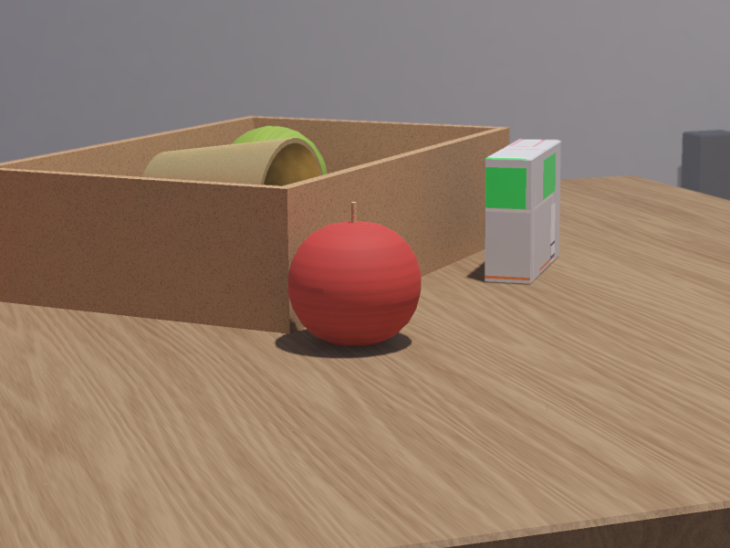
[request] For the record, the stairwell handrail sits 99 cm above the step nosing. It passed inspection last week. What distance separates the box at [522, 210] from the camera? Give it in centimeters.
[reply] 93.9
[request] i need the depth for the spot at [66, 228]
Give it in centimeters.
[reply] 88.6
